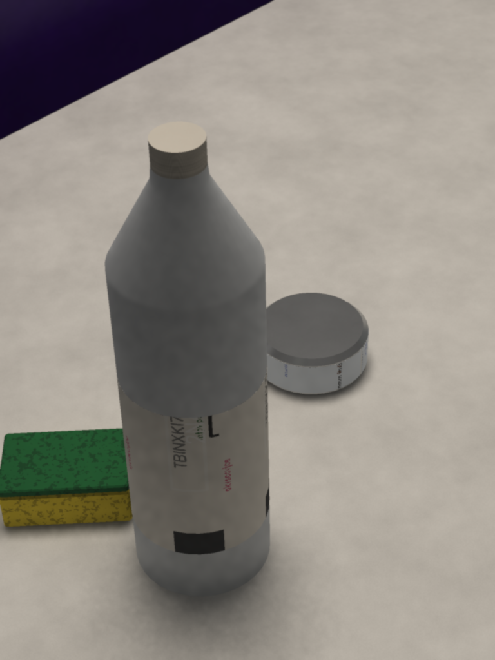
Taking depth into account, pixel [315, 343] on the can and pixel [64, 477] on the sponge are 21.5 cm apart.
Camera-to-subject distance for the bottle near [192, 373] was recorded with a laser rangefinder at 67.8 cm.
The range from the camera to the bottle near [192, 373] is 67.8 cm.
